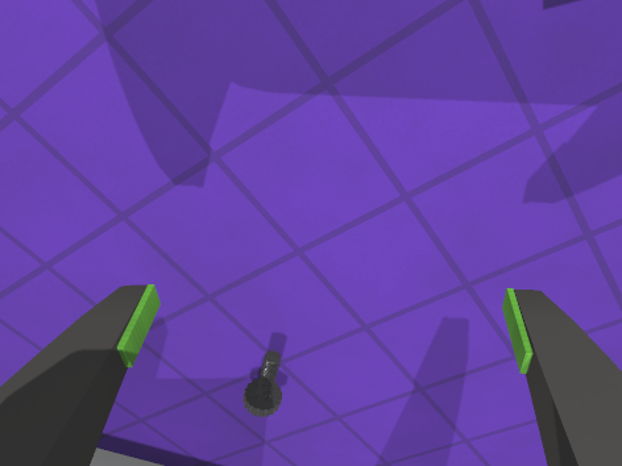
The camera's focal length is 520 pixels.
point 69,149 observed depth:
0.153 m
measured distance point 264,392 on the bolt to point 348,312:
0.046 m
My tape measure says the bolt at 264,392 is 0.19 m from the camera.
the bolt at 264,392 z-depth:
0.19 m
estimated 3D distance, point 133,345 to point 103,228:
0.057 m
